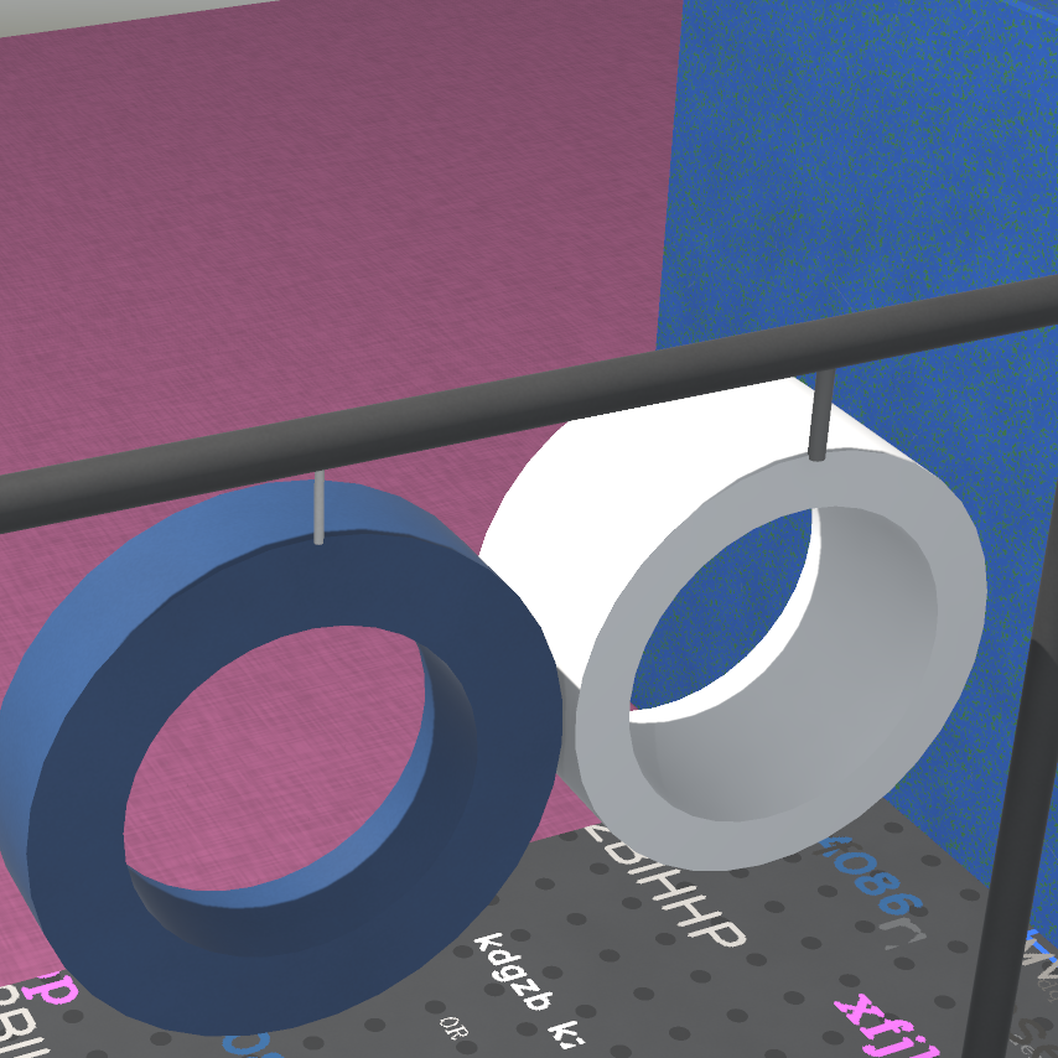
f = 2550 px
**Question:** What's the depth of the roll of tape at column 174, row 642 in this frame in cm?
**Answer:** 47.1 centimetres

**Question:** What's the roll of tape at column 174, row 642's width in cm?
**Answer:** 11.3 centimetres

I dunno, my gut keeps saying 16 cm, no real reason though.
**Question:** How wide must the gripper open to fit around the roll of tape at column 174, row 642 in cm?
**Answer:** 11.3 centimetres

